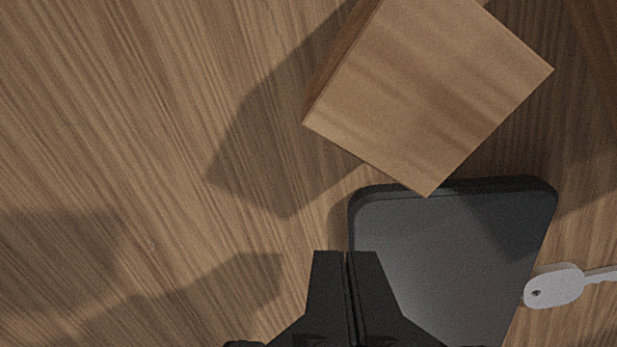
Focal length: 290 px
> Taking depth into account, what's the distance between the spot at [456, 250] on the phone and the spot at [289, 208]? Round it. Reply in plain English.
Around 0.06 meters, point to point.
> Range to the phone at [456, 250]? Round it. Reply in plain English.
Approximately 0.1 meters.
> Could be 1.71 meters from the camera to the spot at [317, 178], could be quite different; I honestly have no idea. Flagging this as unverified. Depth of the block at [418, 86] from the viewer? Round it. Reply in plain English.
Somewhere near 0.05 meters.
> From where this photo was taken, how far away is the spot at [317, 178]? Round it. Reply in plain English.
Looks like 0.1 meters.
